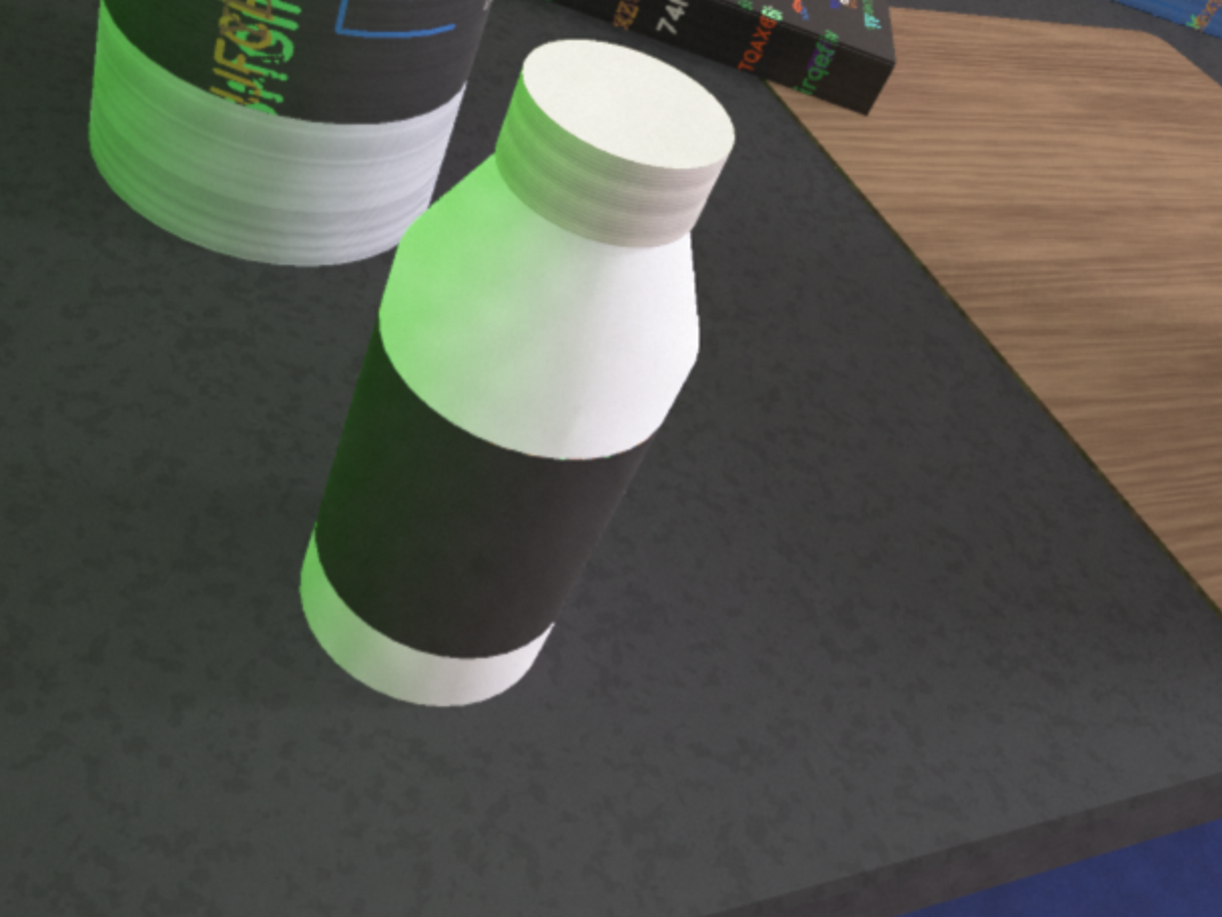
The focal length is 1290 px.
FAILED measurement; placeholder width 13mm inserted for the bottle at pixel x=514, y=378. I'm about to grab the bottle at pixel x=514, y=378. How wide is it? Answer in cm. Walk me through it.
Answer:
Distance ~ 19.3 cm
Edge pixels: (380, 307), (651, 442)
Span in the image = sqrt((651 - 380)**2 + (442 - 307)**2) = 303 px
Real span = distance * span in the image / focal length = 19.3 * 303 / 1290 = 4.5 cm
